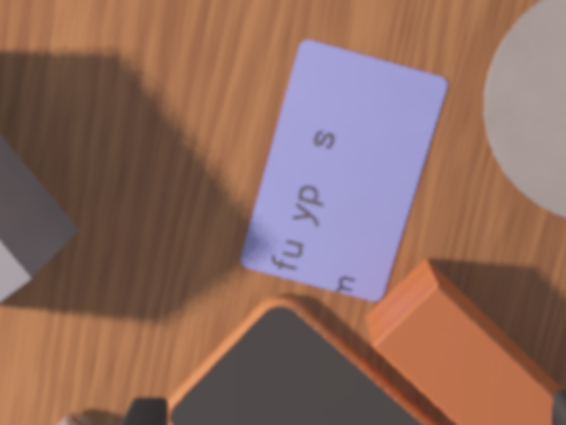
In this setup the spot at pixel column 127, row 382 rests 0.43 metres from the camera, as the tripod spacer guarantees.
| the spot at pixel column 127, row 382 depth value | 0.43 metres |
